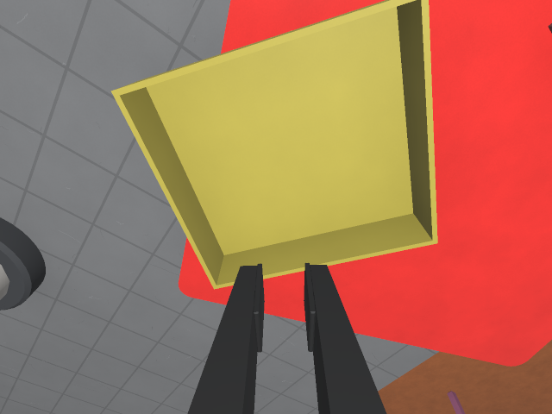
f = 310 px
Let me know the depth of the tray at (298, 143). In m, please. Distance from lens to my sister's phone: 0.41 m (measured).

around 0.2 m

